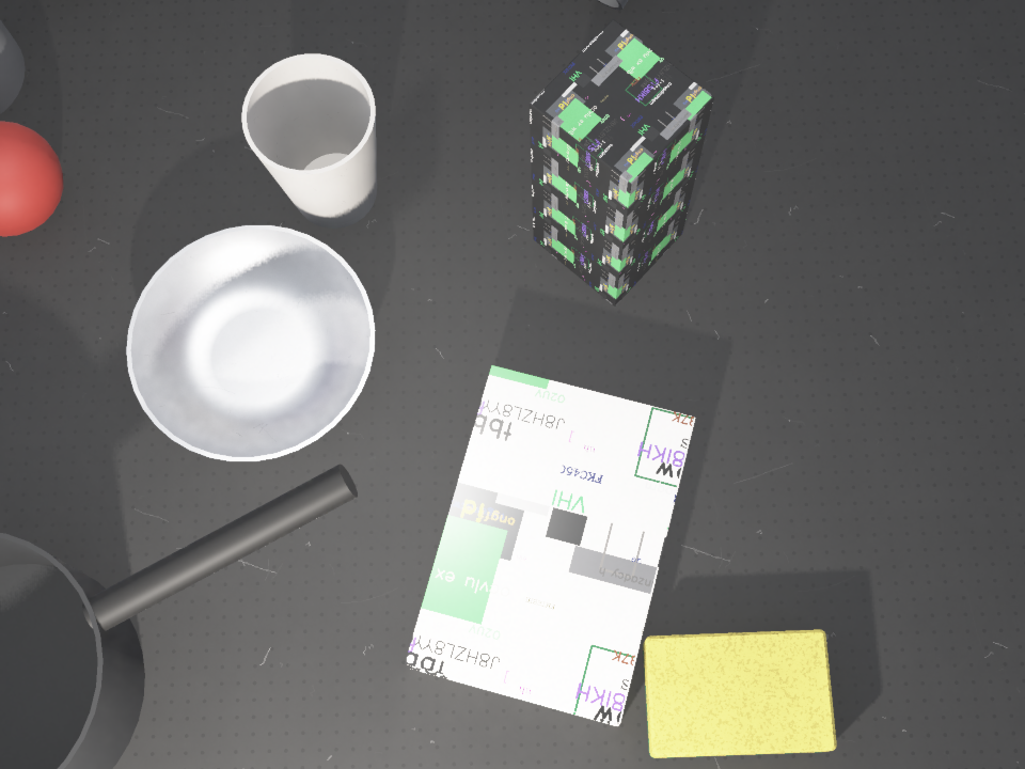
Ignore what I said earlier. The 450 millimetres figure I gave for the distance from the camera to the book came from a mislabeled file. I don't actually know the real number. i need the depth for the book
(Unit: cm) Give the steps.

Actual size ≈ 20.0 cm
Edges: (511, 697), (596, 392)
Size in pixels = √((596 − 511)² + (697 − 392)²) = 317 px
Focal length ≈ 1380 px
Distance = focal length × actual size ÷ size in pixels = 1380 × 20.0 ÷ 317 = 87.1 cm
